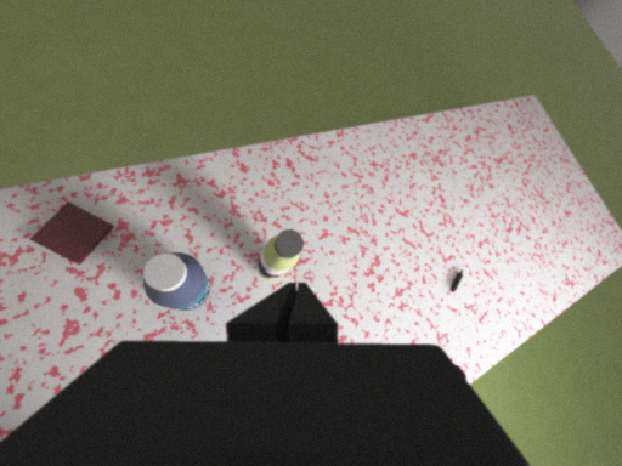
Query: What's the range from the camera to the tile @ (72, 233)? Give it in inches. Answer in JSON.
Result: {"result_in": 13.1}
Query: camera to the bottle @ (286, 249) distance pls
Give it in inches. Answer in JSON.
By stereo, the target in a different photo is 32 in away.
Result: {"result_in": 10.9}
